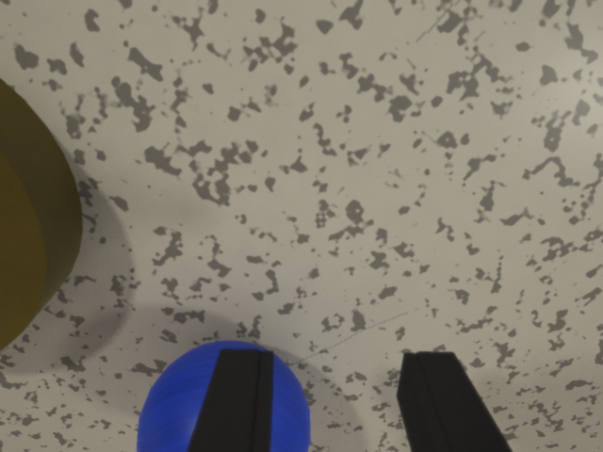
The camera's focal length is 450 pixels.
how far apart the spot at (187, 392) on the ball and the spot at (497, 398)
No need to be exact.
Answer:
13 centimeters
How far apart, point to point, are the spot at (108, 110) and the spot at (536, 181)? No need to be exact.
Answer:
13 centimeters
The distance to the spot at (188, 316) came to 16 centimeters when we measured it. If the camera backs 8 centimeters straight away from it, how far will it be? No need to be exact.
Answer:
24 centimeters
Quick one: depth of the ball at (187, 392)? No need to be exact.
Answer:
13 centimeters
